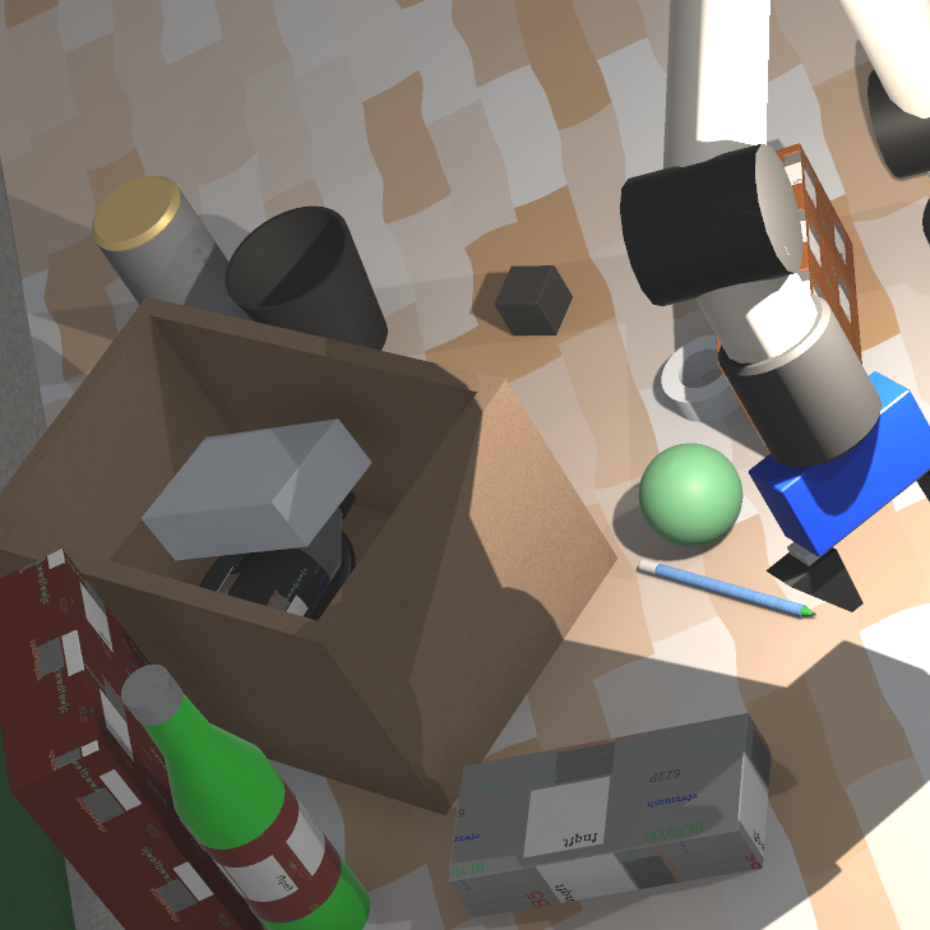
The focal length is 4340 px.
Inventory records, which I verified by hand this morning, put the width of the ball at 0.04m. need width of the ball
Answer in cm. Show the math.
Physical size ≈ 4.0 cm (your figure)
There's nothing to calculate: the width is 4.0 cm.
